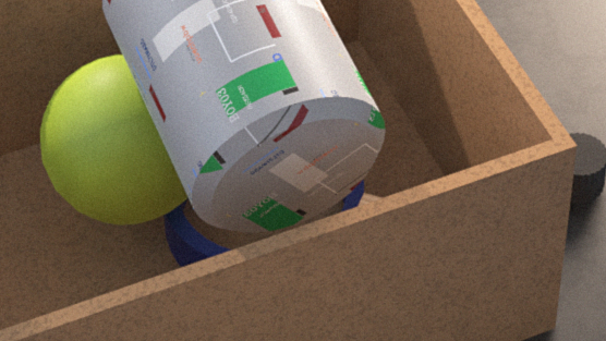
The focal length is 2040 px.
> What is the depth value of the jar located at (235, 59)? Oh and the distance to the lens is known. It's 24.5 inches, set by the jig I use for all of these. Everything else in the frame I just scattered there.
24.5 inches
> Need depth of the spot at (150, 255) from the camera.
28.8 inches
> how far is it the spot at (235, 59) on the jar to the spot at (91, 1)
4.8 inches
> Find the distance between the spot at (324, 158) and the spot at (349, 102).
0.9 inches
